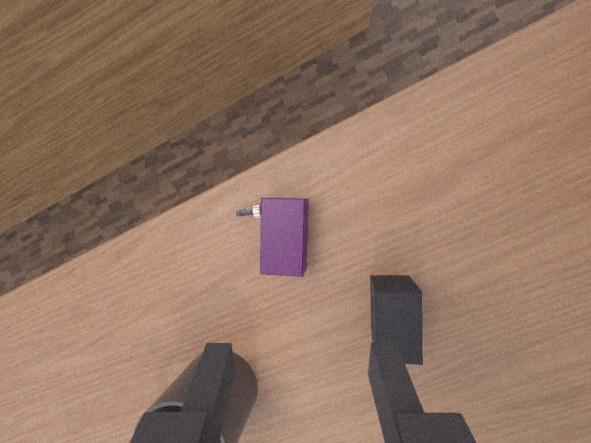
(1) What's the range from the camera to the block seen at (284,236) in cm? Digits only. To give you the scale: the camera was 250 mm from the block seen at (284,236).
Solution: 25
